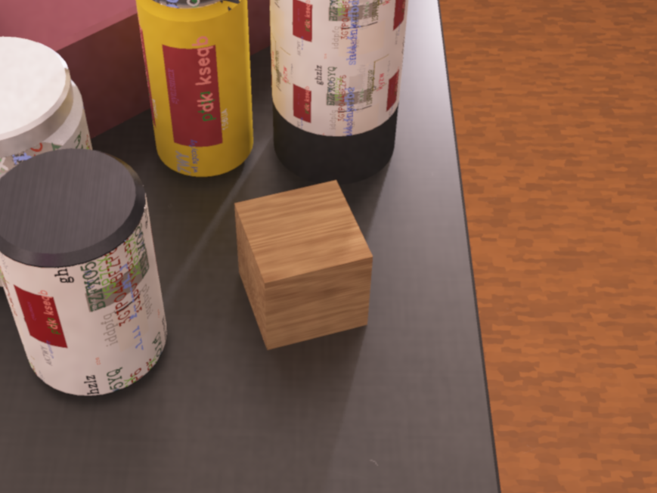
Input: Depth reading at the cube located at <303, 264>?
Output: ~51 cm
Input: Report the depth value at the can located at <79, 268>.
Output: ~44.5 cm
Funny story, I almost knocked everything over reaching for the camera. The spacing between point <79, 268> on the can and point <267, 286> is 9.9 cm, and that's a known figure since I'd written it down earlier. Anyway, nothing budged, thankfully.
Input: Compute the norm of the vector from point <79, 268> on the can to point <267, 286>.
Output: 9.9 cm
